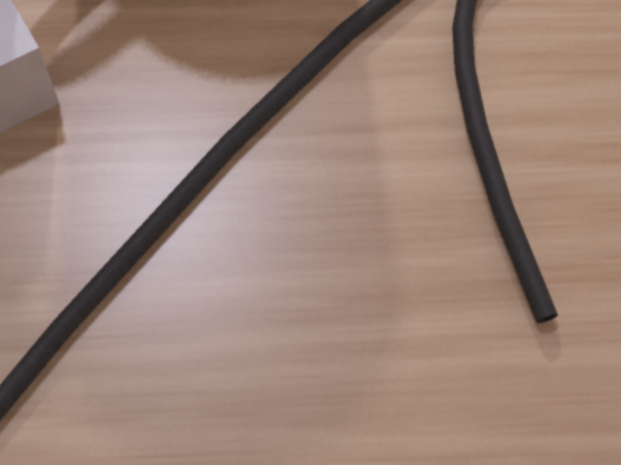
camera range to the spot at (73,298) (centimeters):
29.9
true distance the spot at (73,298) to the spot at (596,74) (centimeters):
15.7
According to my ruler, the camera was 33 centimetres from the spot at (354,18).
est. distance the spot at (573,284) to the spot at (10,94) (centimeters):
15.6
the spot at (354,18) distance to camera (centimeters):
33
